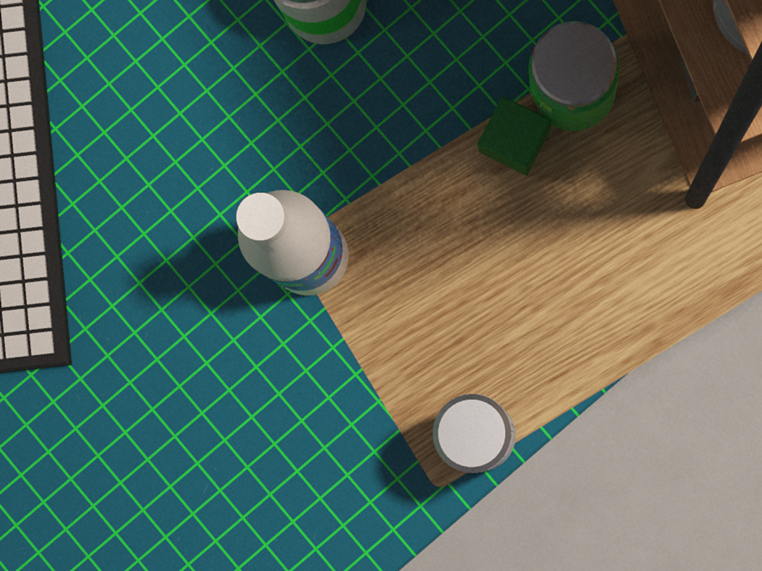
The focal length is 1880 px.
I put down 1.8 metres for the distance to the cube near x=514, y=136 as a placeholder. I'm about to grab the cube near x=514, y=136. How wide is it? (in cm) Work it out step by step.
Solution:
Distance from the camera ≈ 137.1 cm
Edges: (487, 122), (540, 148)
Size in pixels = √((540 - 487)² + (148 - 122)²) = 59 px
Actual size = distance from the camera · size in pixels / focal length = 137.1 · 59 / 1880 = 4.3 cm
